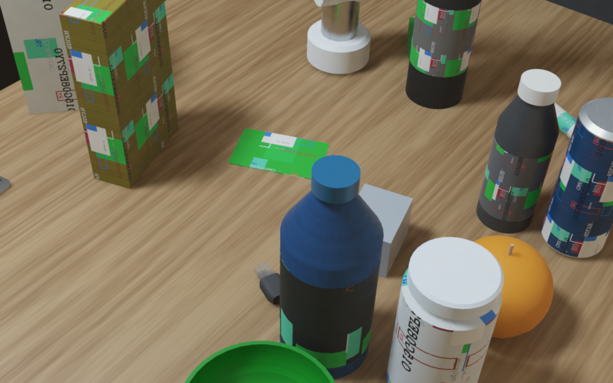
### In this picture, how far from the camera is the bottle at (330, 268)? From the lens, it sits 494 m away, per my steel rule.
About 494 millimeters, going by the photo. Is 494 m a typo?

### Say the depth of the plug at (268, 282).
The plug at (268, 282) sits about 625 millimeters away.

